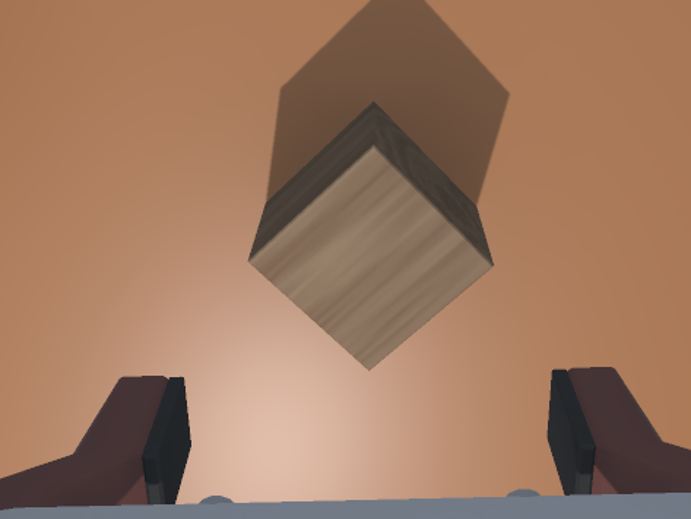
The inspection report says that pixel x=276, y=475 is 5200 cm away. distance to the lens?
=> 5200 cm can't be right. It looks like about 27 cm.
